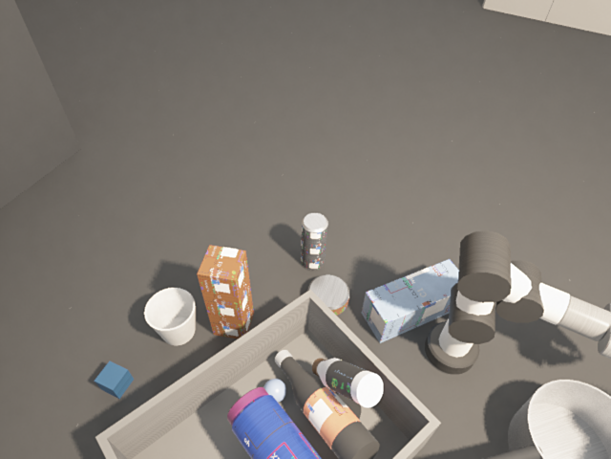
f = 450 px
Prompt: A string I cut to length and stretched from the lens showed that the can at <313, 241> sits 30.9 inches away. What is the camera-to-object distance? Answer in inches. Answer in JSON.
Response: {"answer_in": 30.9}

